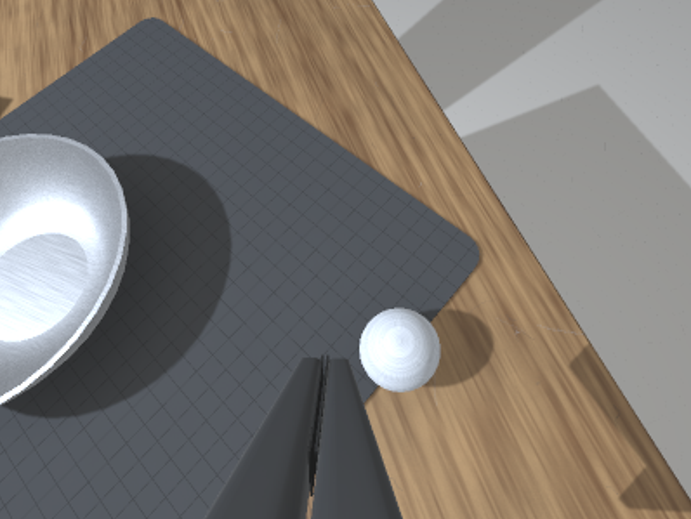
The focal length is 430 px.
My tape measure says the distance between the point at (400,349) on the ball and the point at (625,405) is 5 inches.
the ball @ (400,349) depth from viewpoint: 8.2 inches
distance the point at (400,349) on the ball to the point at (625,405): 5 inches
